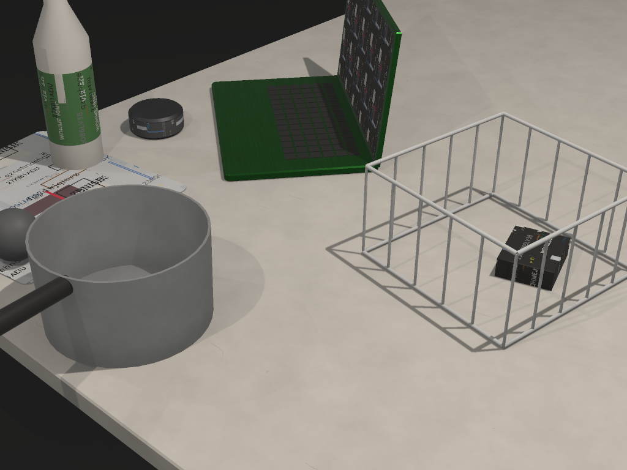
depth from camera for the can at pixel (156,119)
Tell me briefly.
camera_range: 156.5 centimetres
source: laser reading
156.5 centimetres.
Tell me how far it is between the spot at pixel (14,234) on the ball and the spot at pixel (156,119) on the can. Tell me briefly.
40.2 centimetres
